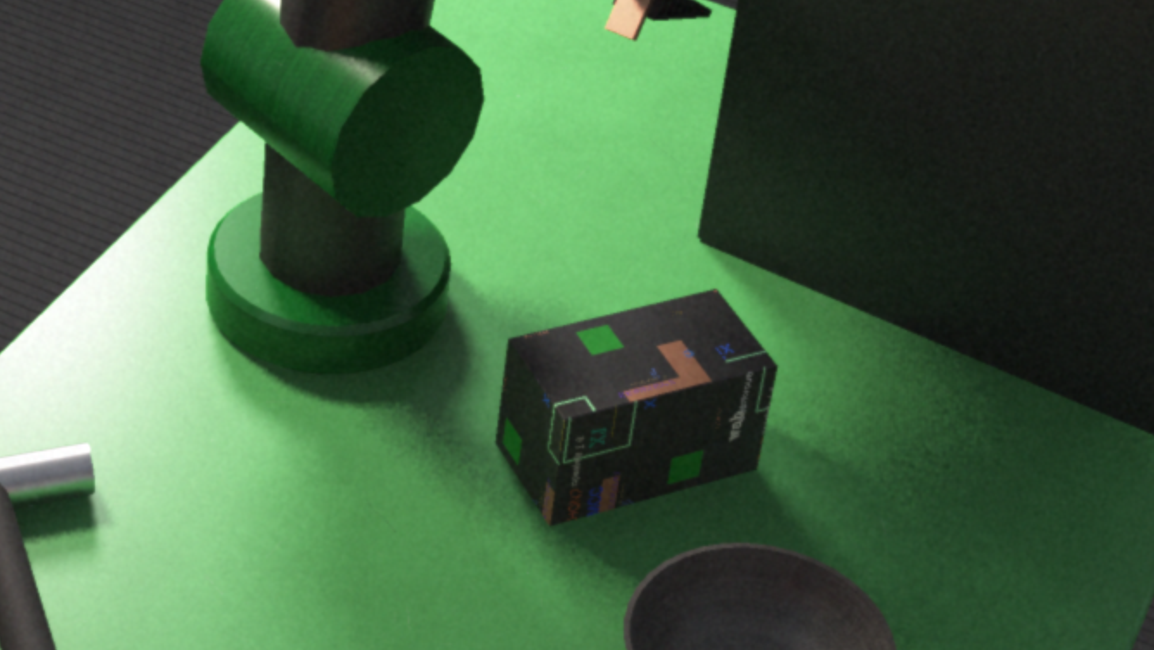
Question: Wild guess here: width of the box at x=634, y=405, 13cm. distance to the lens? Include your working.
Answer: Physical size ≈ 9.8 cm
Edge pixels: (613, 314), (659, 495)
Size in the image = √((659 − 613)² + (495 − 314)²) = 187 px
Focal length ≈ 2750 px
Depth = focal length × physical size ÷ size in the image = 2750 × 9.8 ÷ 187 = 144.1 cm
